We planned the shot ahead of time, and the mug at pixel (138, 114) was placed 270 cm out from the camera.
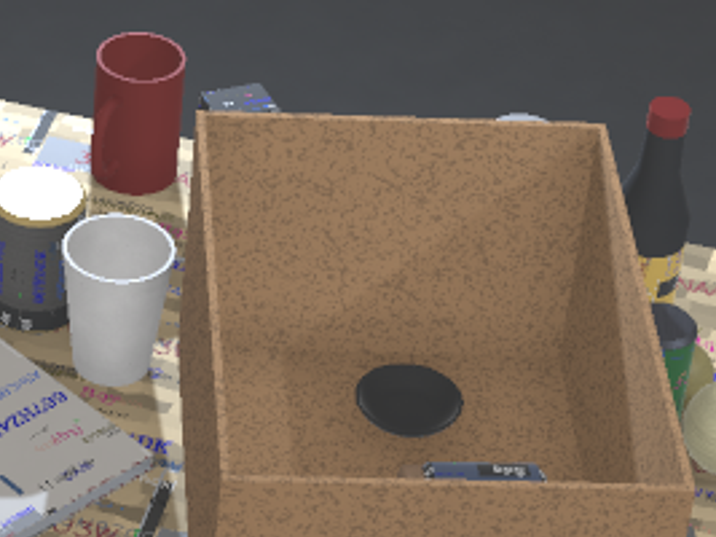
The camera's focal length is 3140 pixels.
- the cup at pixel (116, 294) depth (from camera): 247 cm
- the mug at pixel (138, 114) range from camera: 270 cm
